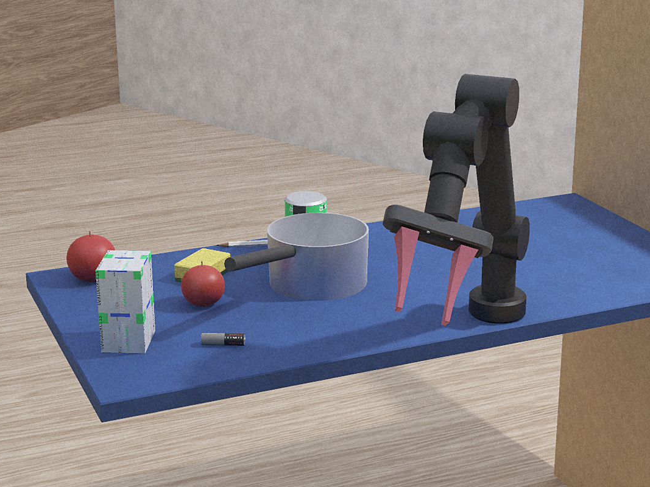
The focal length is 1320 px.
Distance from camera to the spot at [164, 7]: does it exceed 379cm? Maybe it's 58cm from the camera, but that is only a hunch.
yes

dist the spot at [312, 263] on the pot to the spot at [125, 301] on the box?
approx. 34cm

